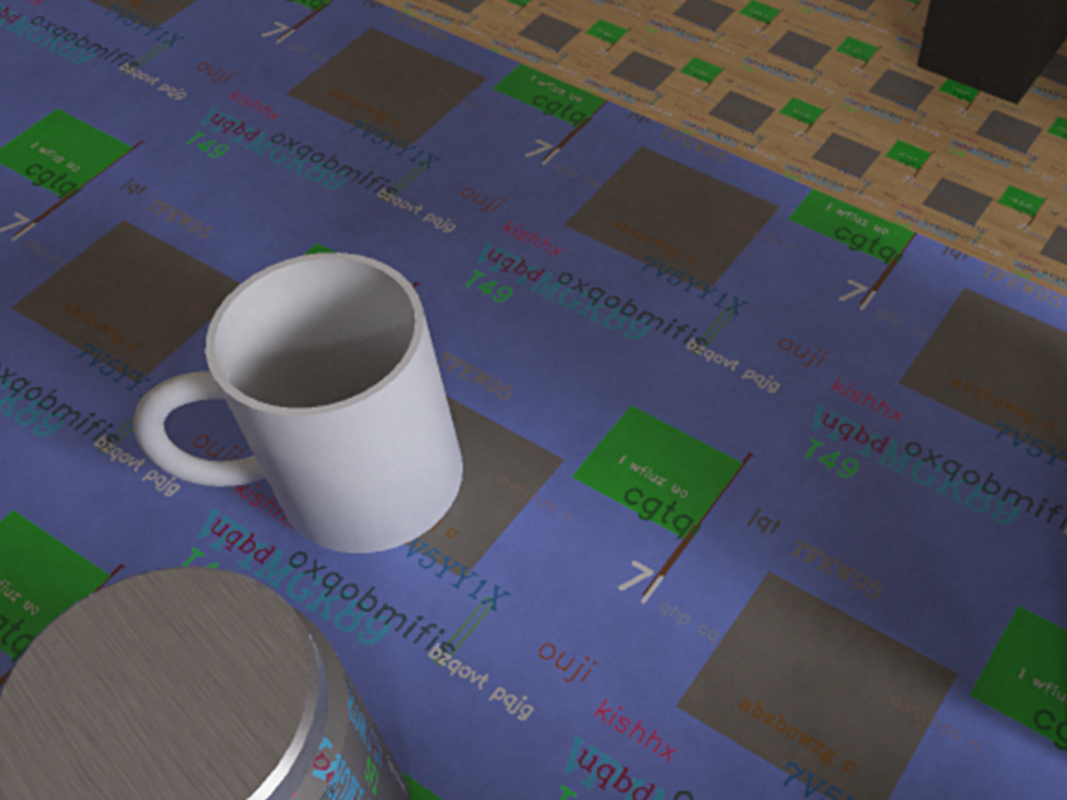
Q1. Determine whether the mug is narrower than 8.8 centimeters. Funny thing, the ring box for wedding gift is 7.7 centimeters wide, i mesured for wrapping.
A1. Nope.

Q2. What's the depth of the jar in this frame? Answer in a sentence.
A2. The jar sits about 28.6 centimeters away.

